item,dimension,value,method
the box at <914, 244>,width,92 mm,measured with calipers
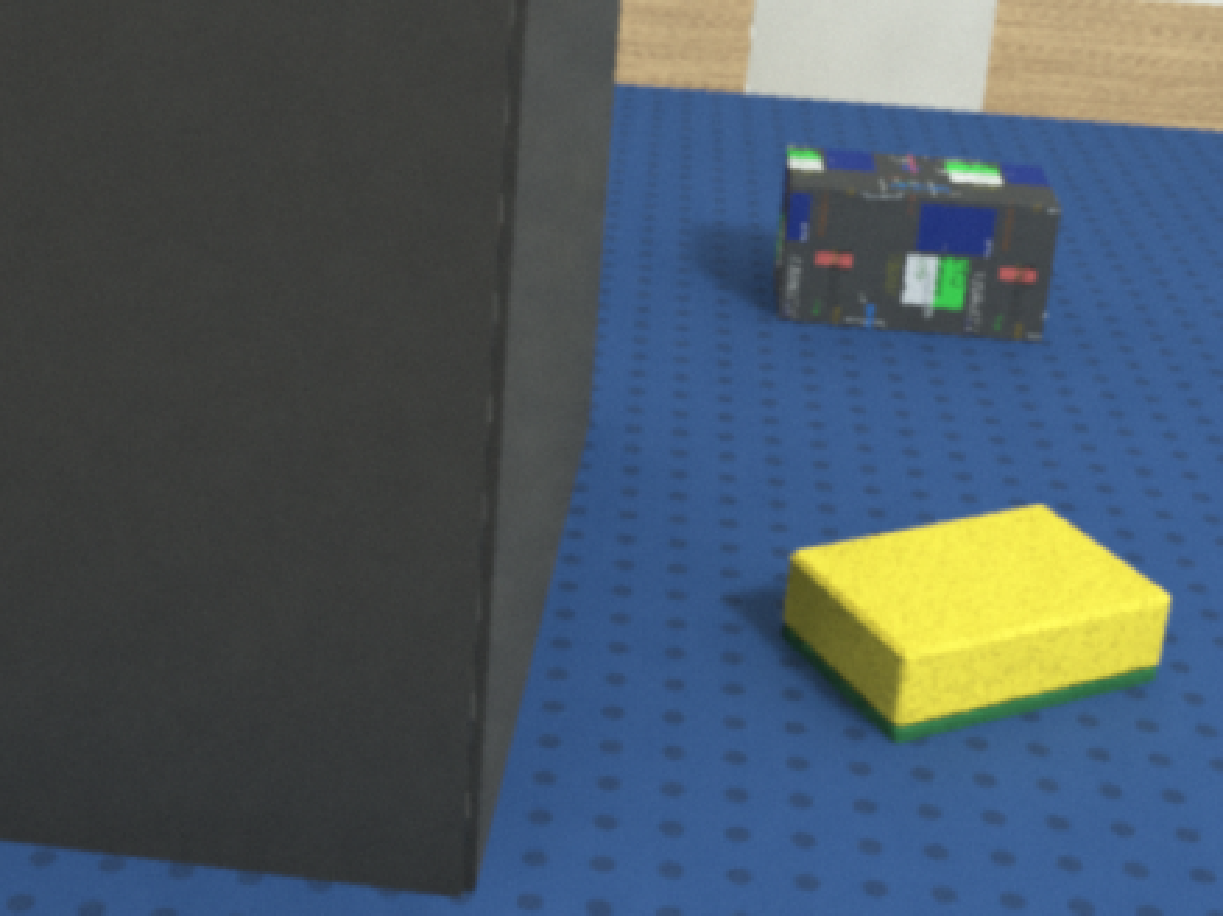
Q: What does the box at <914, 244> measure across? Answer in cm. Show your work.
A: True span = 9.2 cm (as stated)
There's nothing to calculate: the width is 9.2 cm.
